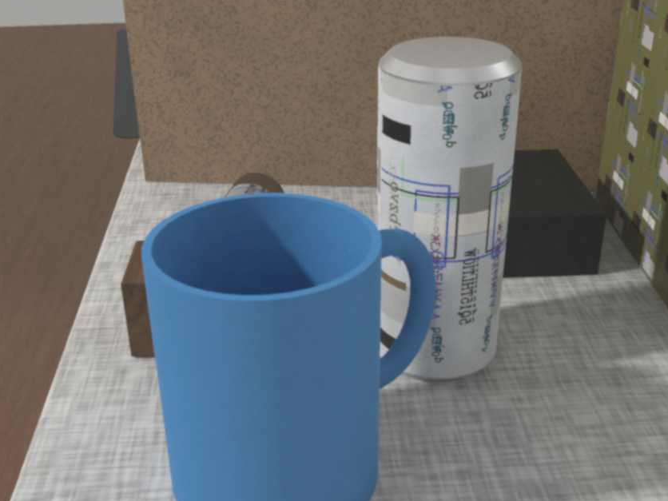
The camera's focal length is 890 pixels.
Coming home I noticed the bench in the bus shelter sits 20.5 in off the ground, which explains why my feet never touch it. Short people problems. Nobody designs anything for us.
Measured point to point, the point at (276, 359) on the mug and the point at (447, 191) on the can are 4.2 in apart.
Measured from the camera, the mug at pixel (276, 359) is 10.2 in away.
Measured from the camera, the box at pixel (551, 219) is 17.4 in away.
